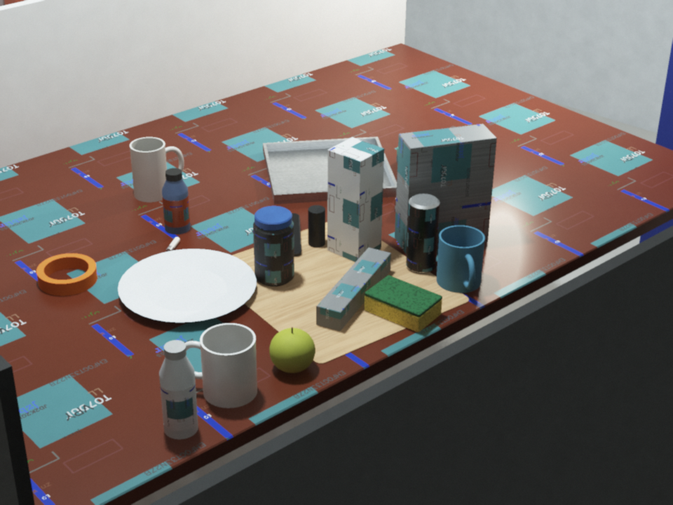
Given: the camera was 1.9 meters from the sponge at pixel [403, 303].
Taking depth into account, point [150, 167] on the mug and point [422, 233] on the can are 0.57 meters apart.
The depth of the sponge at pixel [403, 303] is 1.9 meters.
